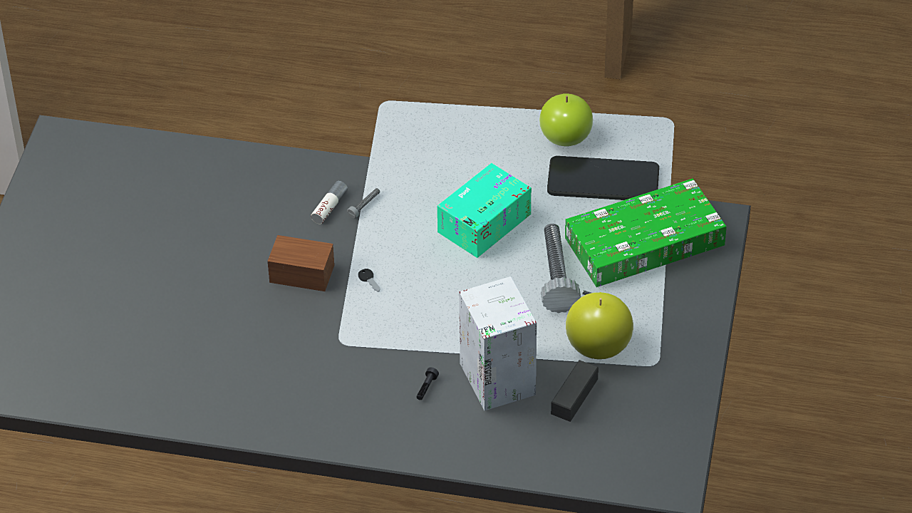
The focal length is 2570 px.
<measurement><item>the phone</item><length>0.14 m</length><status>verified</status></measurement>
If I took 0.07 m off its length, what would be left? 0.07 m
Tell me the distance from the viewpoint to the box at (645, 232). 3.17 m
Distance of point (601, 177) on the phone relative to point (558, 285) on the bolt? 0.23 m
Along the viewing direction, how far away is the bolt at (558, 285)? 3.1 m
